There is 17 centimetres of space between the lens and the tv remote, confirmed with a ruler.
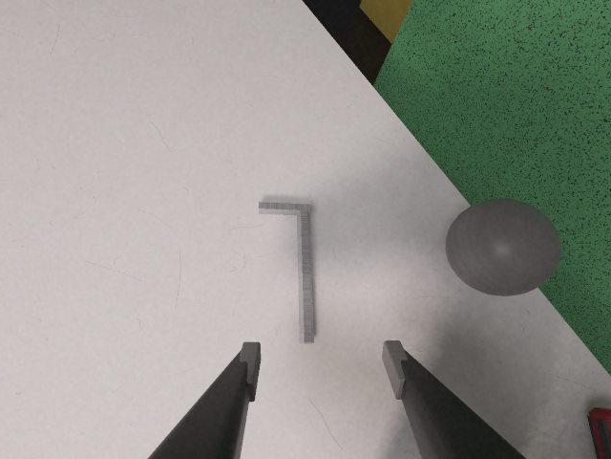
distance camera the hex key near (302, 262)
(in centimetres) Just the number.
17.7
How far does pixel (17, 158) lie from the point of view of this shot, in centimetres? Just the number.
17.9
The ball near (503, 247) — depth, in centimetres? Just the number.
15.2
